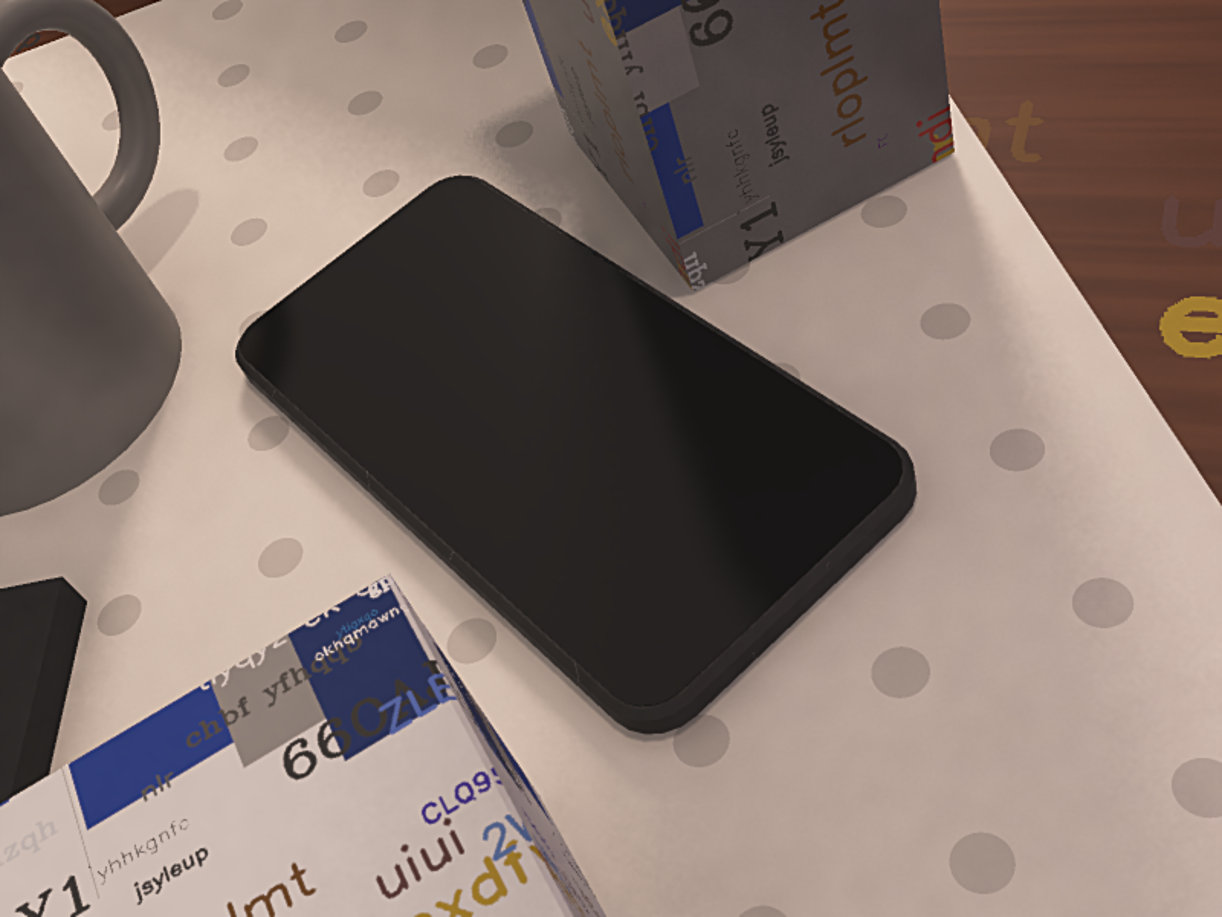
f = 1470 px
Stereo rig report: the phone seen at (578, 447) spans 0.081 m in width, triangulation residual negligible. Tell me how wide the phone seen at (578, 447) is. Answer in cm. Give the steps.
Actual size = 8.1 cm (from the question)
Answer: 8.1 cm
